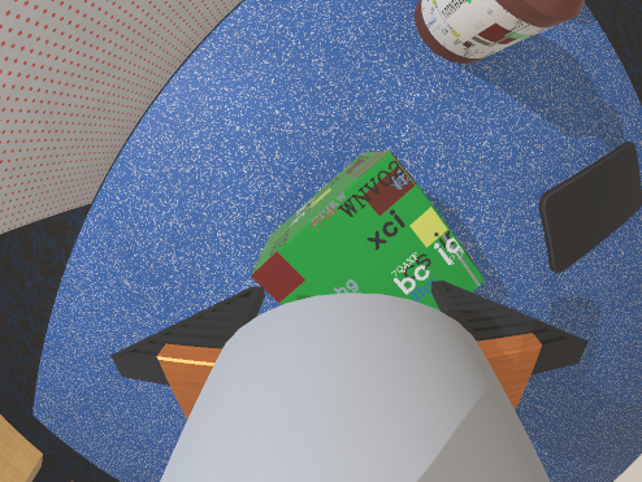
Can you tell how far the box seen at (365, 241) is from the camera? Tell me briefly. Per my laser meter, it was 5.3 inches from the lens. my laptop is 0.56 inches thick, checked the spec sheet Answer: 5.3 inches, as you mentioned.
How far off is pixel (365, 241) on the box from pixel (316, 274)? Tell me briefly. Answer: It comes to 1.1 inches.
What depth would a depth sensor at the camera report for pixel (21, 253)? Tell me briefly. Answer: 32.3 inches.
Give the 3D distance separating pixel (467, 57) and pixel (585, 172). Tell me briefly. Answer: I get 5.9 inches.
